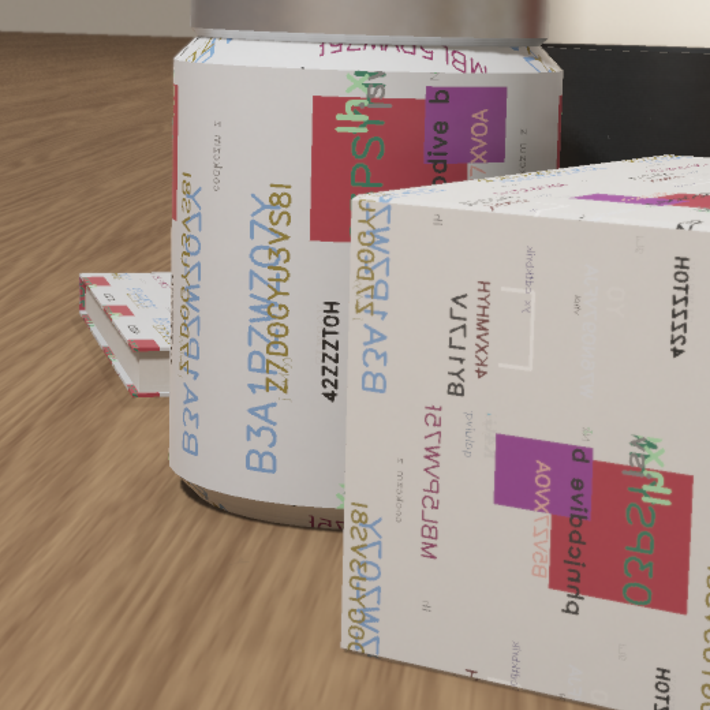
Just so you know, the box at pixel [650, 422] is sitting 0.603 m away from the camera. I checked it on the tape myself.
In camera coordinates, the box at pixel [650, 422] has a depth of 0.603 m.
